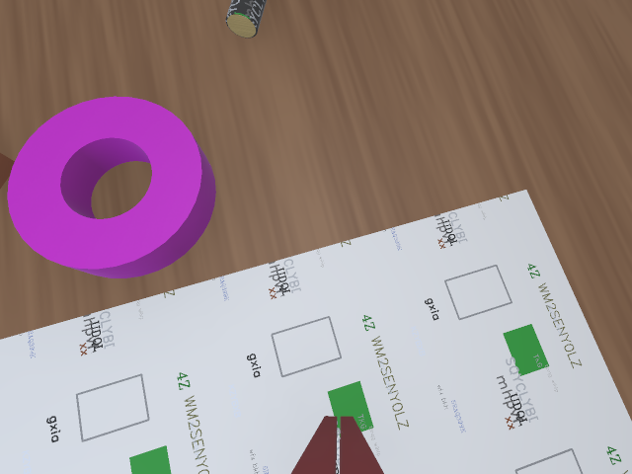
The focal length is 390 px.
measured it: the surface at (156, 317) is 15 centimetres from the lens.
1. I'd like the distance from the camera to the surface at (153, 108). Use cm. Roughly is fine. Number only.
15
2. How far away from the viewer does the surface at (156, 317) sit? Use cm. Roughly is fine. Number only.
15
